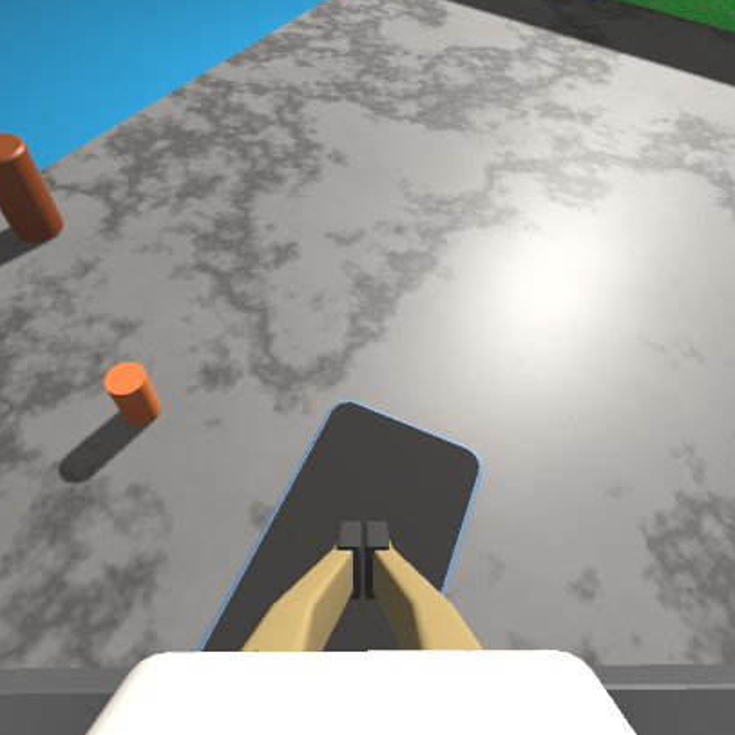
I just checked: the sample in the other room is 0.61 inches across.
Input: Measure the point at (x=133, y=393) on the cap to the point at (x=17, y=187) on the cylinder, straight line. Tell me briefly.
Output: Straight line: 5.7 inches.
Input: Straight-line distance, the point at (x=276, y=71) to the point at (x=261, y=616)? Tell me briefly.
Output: approx 16.5 inches
